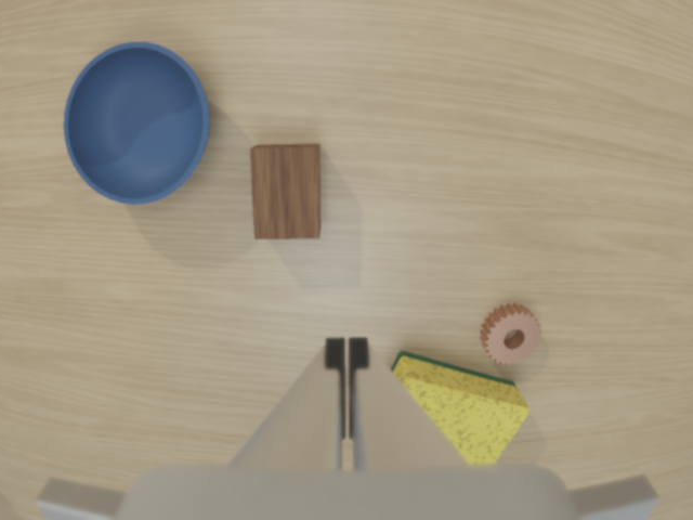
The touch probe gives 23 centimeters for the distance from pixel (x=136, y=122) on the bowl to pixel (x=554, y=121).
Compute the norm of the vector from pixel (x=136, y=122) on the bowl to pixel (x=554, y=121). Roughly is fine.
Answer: 23 centimeters
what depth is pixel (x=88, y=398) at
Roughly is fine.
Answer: The camera is 29 centimeters from pixel (x=88, y=398).
